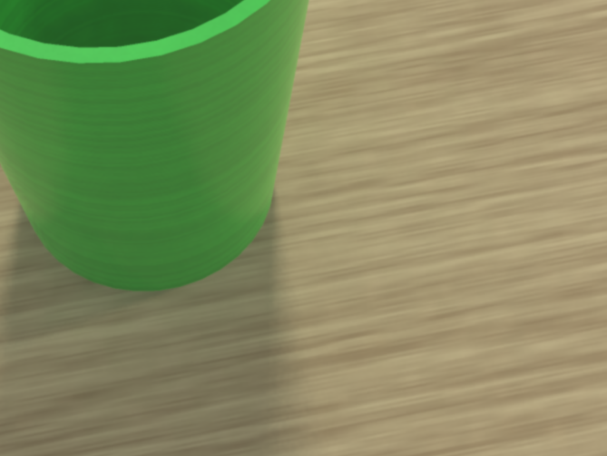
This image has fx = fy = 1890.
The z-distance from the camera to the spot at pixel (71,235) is 37 cm.
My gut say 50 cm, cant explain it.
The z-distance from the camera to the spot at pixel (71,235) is 37 cm.
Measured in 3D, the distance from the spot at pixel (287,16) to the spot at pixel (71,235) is 8 cm.
